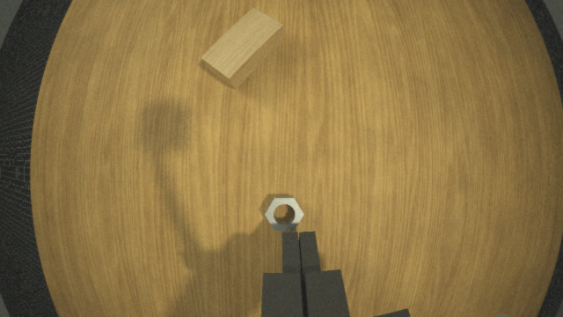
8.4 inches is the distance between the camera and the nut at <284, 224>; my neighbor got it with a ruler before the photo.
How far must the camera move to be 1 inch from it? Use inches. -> That comes to 7.4 inches.
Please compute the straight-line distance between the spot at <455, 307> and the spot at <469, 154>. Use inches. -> I get 9.7 inches.
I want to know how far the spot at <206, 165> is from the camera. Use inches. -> The camera is 9.1 inches from the spot at <206, 165>.
